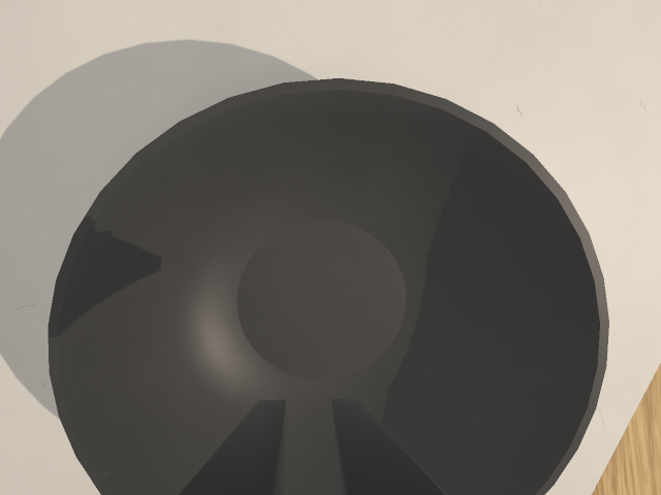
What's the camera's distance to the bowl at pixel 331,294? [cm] 23.3 centimetres
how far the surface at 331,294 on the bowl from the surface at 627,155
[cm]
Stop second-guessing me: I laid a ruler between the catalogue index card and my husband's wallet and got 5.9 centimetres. 13.5 centimetres
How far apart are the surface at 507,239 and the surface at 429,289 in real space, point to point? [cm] 4.4 centimetres
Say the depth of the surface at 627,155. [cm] 23.1 centimetres
